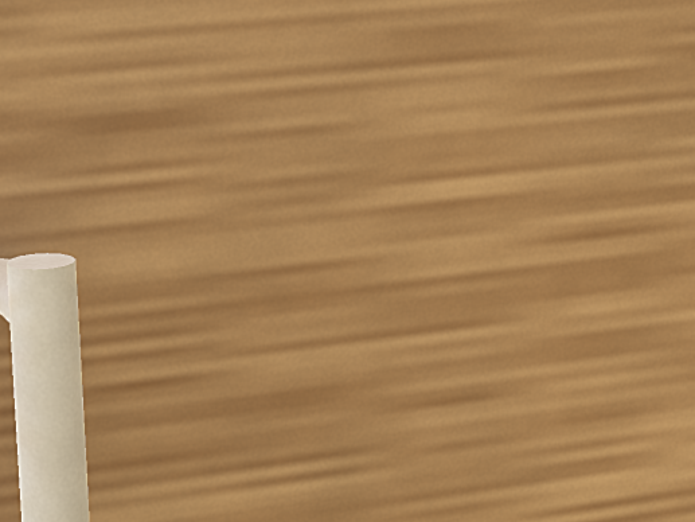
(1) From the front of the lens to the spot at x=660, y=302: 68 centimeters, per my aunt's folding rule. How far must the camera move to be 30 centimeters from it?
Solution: That would be 38 centimeters.
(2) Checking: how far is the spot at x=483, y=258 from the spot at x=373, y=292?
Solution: I get 2.8 centimeters.
